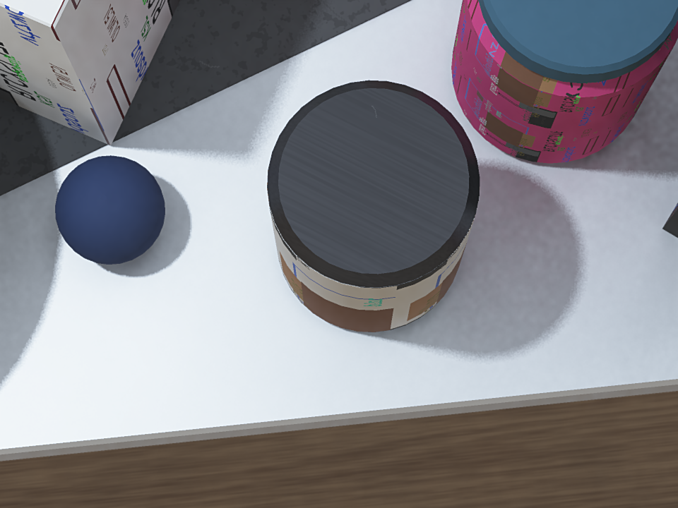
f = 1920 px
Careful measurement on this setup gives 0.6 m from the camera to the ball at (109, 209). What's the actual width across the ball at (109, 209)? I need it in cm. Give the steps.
Depth ≈ 60.0 cm, as given
Opposite edges: (55, 209), (164, 209)
Size in the image = 164 - 55 = 109 px
Physical size = depth * size in the image / focal length = 60.0 * 109 / 1920 = 3.4 cm
